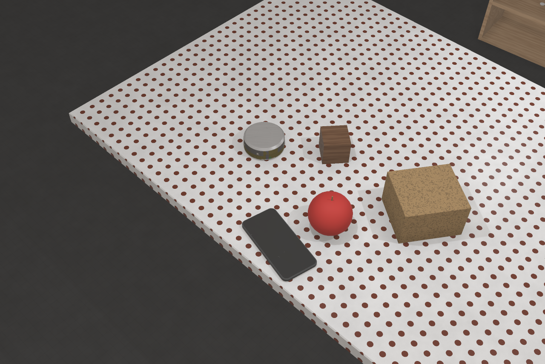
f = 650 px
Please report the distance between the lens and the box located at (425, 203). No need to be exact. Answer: 46 inches.
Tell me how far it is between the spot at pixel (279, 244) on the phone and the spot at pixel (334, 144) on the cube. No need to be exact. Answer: 10 inches.
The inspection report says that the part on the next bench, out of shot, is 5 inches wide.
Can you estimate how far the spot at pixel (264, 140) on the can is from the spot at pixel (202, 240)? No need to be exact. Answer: 35 inches.
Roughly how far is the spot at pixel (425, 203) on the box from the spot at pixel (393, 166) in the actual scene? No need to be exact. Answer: 7 inches.
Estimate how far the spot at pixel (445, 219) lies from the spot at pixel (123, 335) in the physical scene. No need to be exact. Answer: 44 inches.
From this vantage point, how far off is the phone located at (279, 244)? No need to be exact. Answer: 47 inches.
